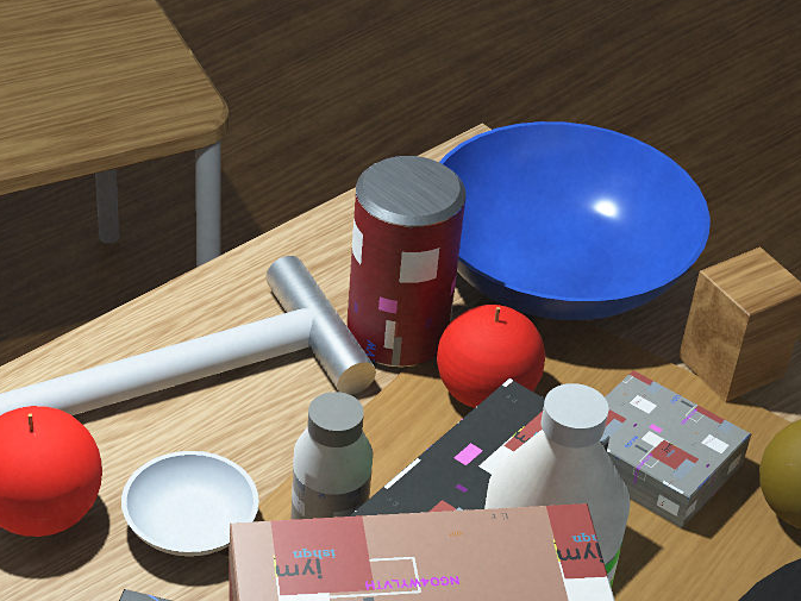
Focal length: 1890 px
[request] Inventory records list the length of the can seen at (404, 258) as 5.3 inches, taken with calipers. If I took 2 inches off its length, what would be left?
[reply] 3.3 inches
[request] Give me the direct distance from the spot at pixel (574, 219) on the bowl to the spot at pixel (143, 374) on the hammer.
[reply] 13.5 inches
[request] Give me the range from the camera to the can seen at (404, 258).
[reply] 45.2 inches
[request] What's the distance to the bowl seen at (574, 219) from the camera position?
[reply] 51.8 inches
